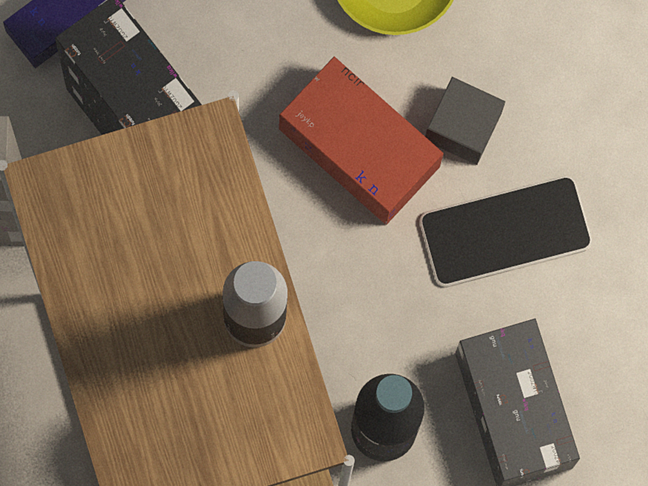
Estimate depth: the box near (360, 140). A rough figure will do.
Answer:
3.2 metres
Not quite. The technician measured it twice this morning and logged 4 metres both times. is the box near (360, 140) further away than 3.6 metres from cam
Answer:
yes
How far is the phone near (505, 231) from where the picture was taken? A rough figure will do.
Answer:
4.1 metres
